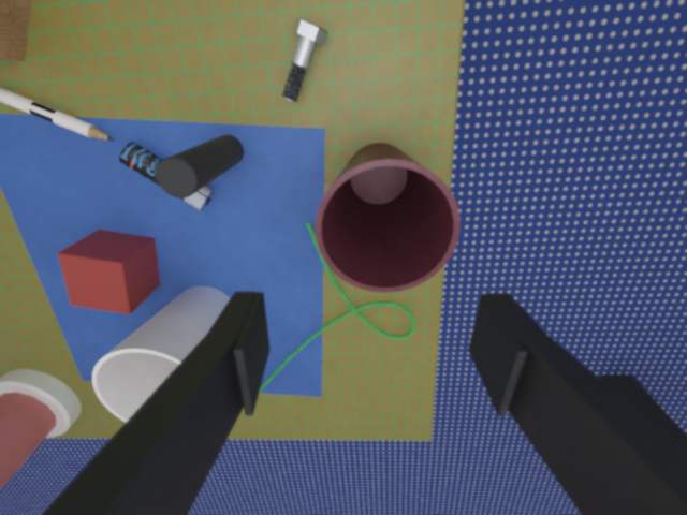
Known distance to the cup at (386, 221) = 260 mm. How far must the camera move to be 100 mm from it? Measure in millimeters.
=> 160 mm
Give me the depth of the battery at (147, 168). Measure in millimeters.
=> roughly 269 mm
